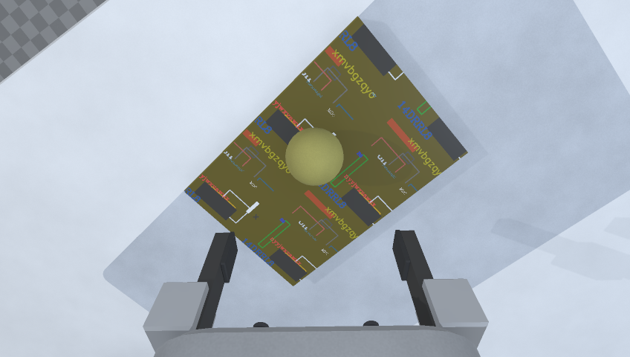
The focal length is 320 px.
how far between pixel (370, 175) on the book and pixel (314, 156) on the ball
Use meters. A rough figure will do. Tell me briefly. Roughly 0.06 m in a straight line.
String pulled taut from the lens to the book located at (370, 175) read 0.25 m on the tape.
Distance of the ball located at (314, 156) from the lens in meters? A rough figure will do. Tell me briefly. Depth: 0.2 m.
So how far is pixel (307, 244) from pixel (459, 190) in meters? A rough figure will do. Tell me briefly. Straight line: 0.13 m.
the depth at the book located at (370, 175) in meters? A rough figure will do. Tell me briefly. According to the information above, 0.25 m.
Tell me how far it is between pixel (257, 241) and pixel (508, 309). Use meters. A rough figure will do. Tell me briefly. 0.25 m
